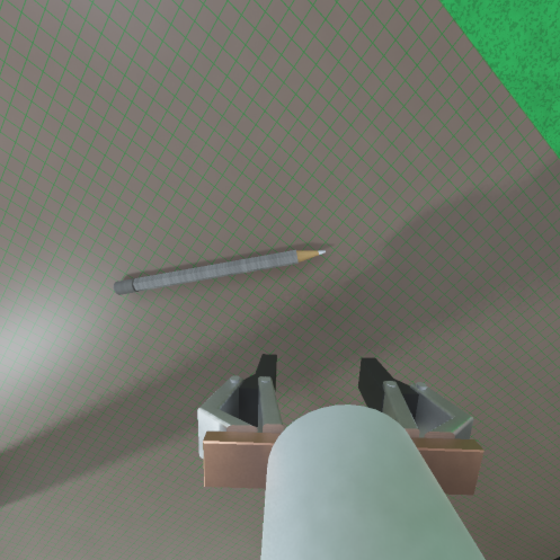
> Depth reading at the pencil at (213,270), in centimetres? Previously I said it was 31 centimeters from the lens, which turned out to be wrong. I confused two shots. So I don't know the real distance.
It's roughly 18.3 centimeters from the lens.
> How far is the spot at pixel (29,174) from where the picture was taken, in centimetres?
Around 17.1 centimeters.
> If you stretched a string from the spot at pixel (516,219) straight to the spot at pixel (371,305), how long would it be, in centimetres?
The distance is about 11.2 centimeters.
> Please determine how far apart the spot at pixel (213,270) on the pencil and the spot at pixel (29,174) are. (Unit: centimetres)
roughly 12.6 centimeters
